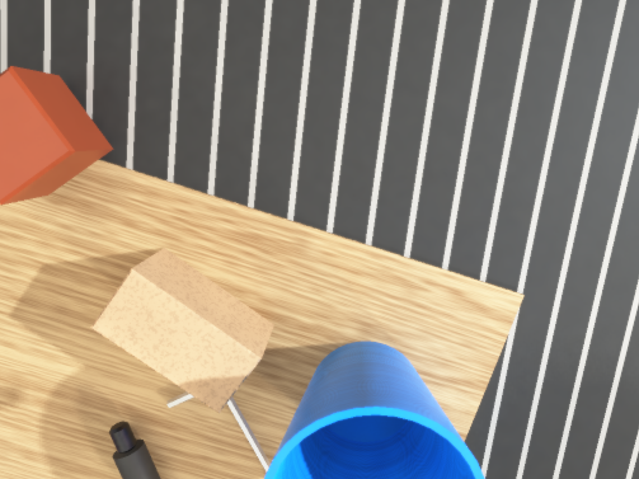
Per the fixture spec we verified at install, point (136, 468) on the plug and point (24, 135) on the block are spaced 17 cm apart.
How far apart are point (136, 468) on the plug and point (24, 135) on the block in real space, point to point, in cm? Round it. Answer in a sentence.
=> It comes to 17 cm.
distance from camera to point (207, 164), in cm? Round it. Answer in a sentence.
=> That's 27 cm.
